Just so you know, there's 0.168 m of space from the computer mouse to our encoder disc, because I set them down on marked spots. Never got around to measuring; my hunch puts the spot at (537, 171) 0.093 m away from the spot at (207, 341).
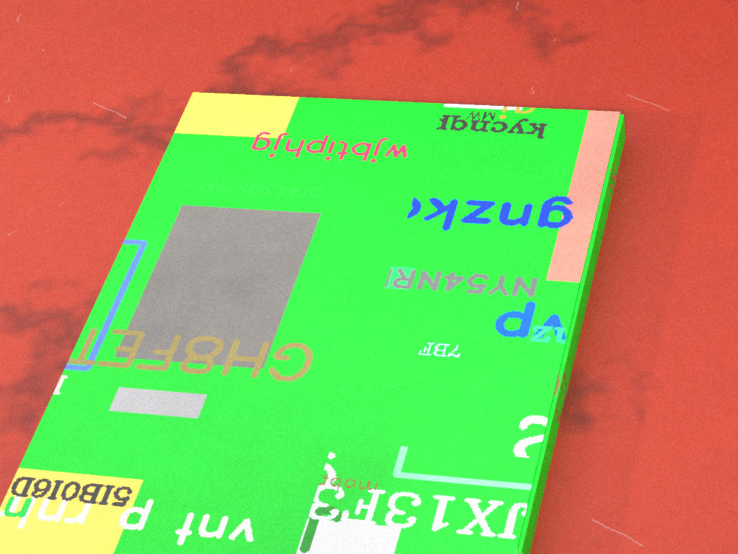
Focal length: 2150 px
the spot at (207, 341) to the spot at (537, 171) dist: 0.106 m
